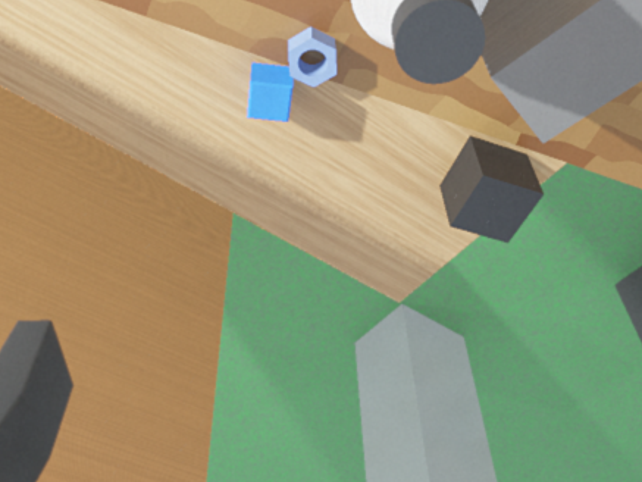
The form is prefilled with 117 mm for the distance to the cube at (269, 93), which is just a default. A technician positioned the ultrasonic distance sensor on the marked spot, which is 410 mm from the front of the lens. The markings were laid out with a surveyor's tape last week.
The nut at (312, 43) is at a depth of 382 mm.
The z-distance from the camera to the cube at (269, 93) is 391 mm.
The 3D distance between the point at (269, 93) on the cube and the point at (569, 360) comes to 1912 mm.
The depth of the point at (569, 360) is 2090 mm.
